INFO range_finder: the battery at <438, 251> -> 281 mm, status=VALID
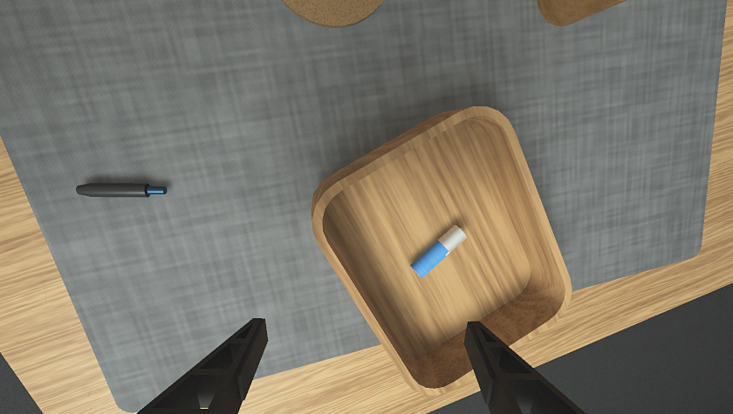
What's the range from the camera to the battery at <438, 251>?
281 mm
